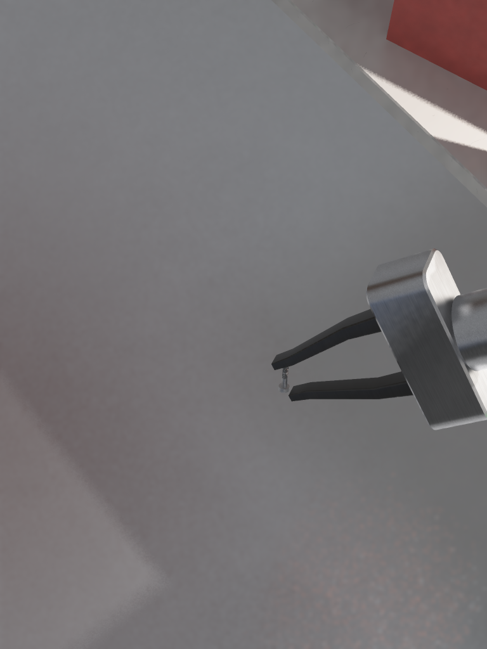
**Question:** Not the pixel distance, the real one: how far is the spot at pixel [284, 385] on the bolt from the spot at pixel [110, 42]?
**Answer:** 53.8 in

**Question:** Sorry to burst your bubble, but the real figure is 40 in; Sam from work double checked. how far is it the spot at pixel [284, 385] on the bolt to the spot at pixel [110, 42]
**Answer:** 40 in

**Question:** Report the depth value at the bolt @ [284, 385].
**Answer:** 28.8 in

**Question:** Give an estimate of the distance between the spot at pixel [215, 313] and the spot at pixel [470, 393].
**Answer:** 31.7 in

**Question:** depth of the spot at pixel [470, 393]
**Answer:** 26.1 in

